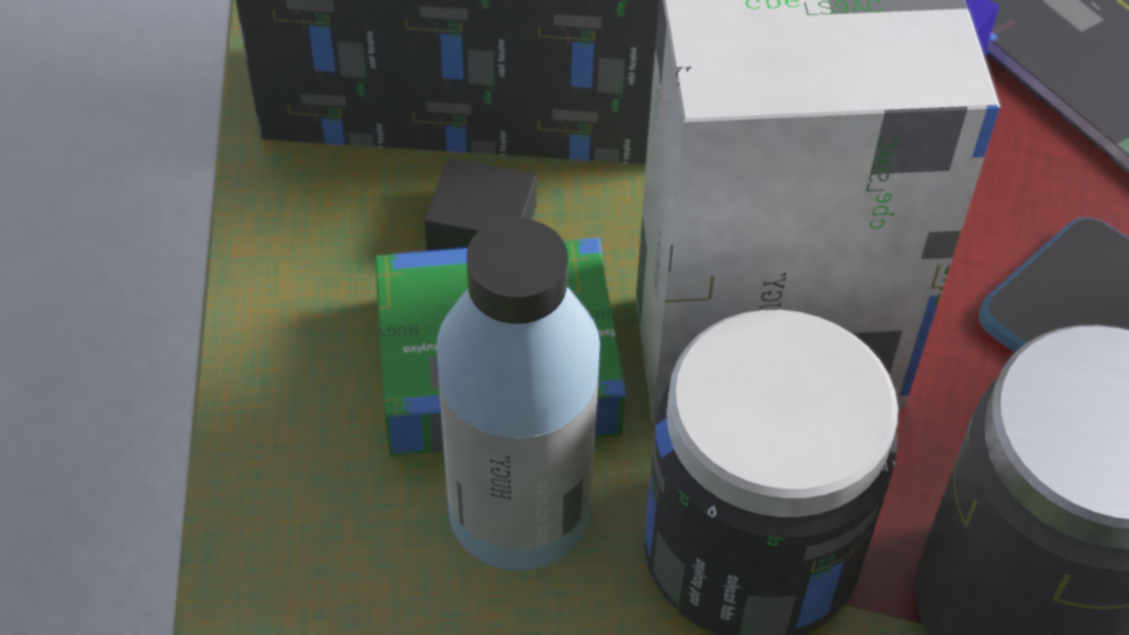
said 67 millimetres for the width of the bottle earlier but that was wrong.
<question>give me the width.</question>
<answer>50 millimetres</answer>
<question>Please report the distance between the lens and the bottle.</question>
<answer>510 millimetres</answer>
